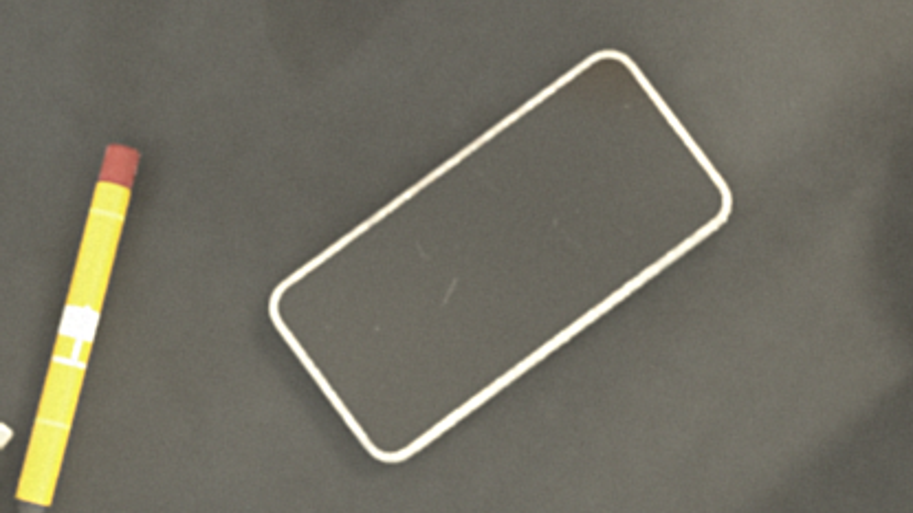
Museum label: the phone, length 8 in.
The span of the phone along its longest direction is 8 in.
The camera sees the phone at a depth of 61 in.
